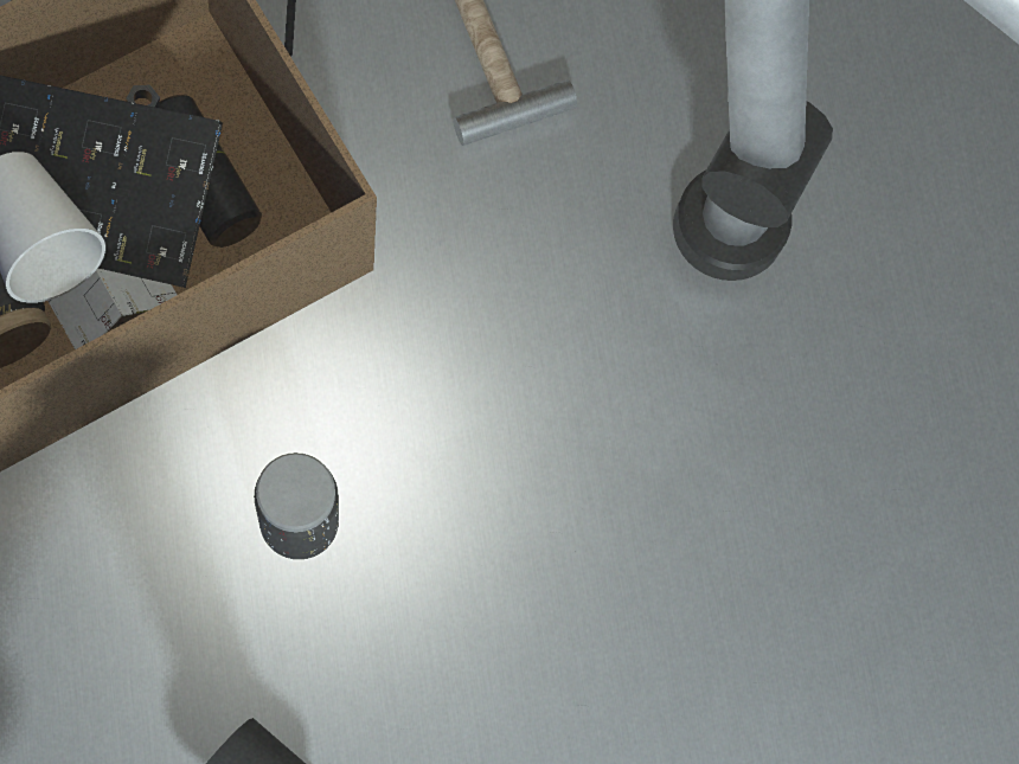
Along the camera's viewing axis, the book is 5 feet out.
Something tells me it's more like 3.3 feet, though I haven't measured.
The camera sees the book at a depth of 5 feet.
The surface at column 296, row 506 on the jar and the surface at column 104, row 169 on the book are 1.1 feet apart.
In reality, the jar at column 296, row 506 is 0.2 feet wide.
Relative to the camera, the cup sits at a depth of 4.7 feet.
